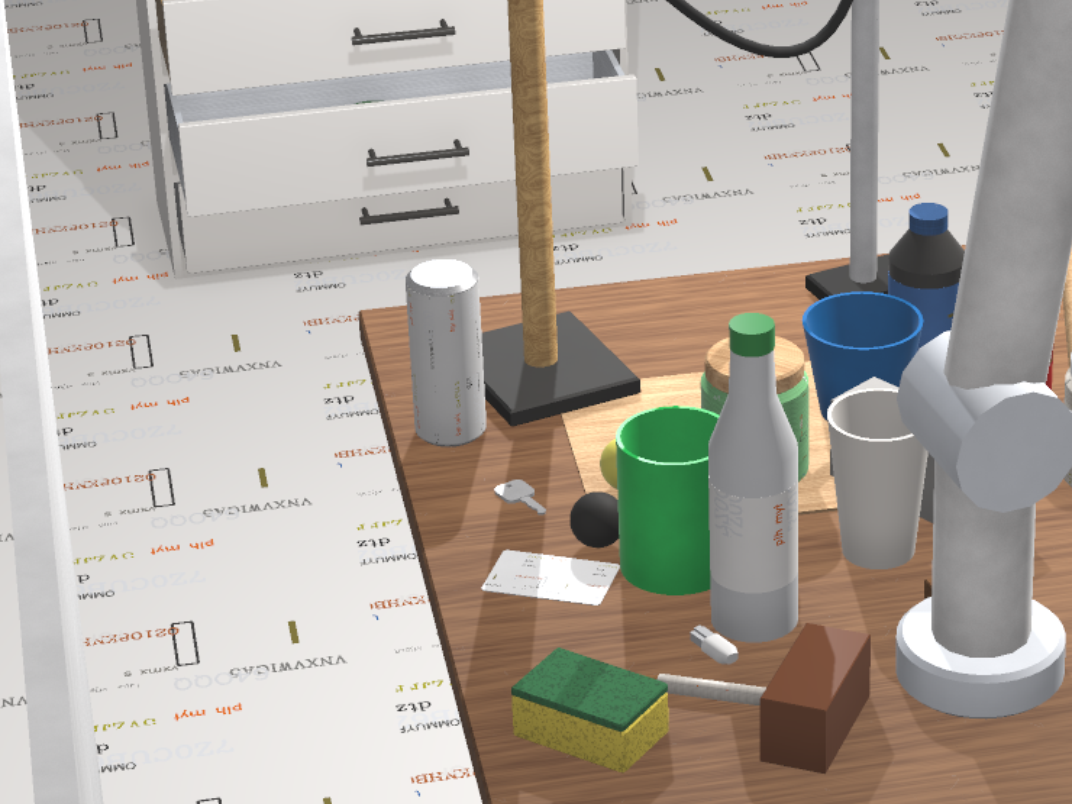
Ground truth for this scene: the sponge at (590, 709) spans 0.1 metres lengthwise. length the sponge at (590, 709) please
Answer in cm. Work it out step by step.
True size = 10.0 cm (given)
So the length is 10.0 cm.
